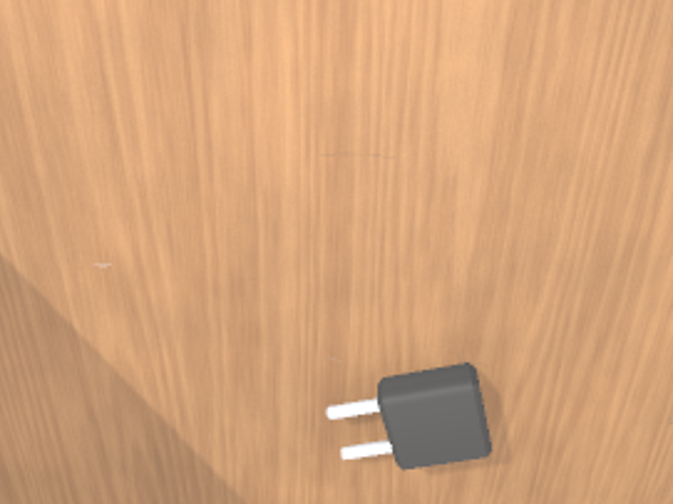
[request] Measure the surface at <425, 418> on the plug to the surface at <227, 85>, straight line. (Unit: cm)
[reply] The distance is about 11.7 centimetres.
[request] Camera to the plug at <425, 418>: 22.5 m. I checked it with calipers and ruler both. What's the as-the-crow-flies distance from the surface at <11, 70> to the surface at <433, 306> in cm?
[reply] Estimated: 13.4 centimetres.
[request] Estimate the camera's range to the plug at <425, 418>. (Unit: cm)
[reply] I think there's been a mix-up: it looks like 22.5 centimetres, not 22.5 m.
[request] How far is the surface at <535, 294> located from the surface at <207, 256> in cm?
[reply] Straight line: 10 centimetres.
